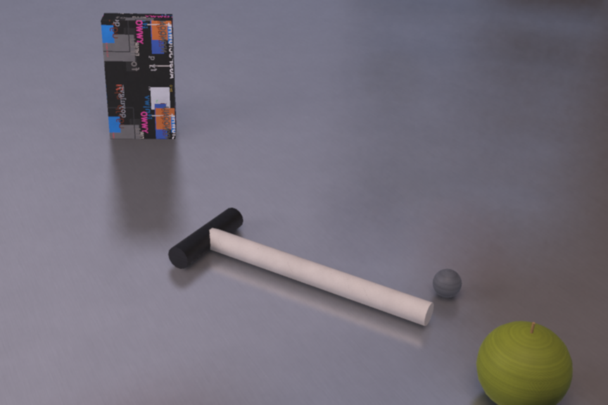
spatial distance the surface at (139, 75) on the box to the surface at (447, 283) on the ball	22 inches
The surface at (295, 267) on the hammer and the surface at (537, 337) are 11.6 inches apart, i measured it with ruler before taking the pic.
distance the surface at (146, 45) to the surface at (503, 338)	28.3 inches
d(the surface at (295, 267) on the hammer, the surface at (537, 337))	11.6 inches
